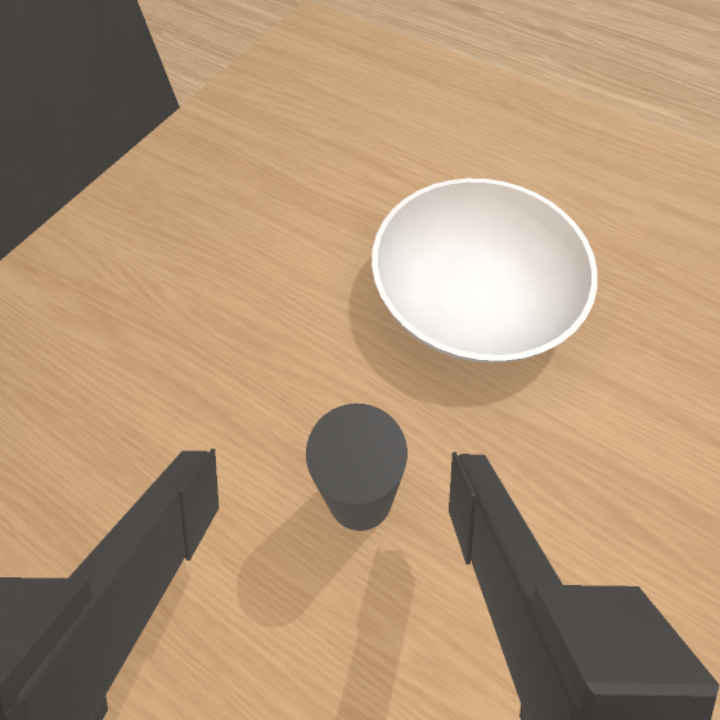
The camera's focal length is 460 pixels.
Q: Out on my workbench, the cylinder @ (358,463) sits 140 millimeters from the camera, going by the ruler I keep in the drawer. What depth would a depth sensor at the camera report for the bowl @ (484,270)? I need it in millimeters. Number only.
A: 270
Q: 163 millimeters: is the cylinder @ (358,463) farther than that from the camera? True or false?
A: False
